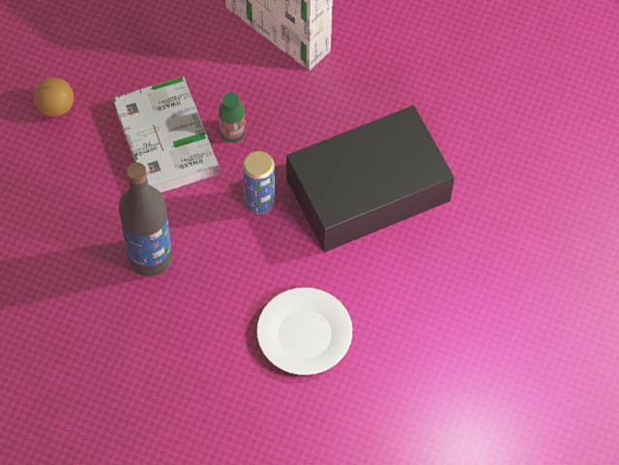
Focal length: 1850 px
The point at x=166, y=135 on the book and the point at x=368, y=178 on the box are 0.4m apart.
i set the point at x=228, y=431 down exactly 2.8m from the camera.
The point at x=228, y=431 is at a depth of 2.8m.
